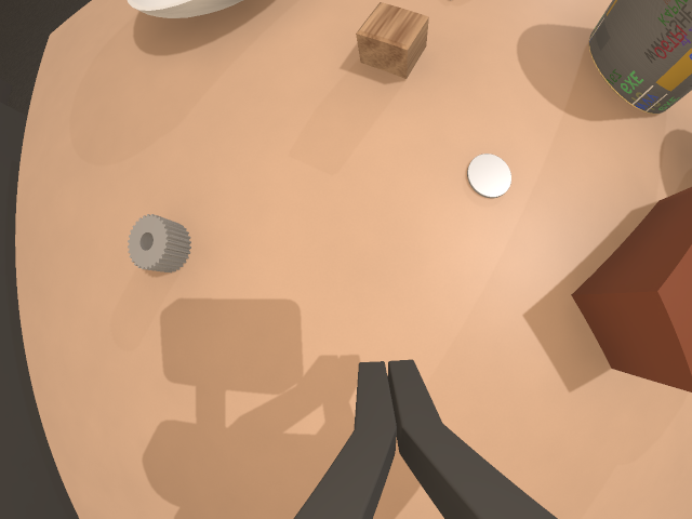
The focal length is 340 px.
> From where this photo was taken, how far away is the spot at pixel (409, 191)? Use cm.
14.6 cm.
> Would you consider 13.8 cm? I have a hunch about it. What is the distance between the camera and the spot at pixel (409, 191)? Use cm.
14.6 cm.
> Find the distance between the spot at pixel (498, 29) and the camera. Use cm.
15 cm.
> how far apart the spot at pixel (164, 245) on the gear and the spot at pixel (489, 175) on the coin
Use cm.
14.8 cm.
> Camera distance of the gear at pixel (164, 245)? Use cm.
13.7 cm.
